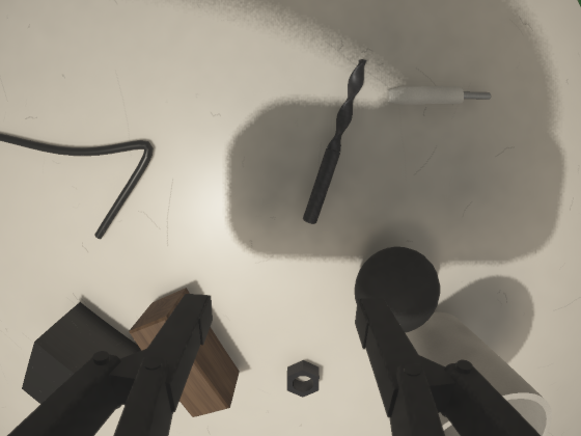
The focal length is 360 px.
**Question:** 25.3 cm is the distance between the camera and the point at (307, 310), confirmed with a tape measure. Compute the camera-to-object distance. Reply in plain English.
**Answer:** 25.3 cm from the camera.

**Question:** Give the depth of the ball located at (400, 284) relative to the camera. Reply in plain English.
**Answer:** 19.2 cm.

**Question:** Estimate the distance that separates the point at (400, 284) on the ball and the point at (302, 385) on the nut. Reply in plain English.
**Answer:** I get 13.1 cm.

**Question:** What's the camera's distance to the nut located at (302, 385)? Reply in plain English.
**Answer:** That's 26.3 cm.

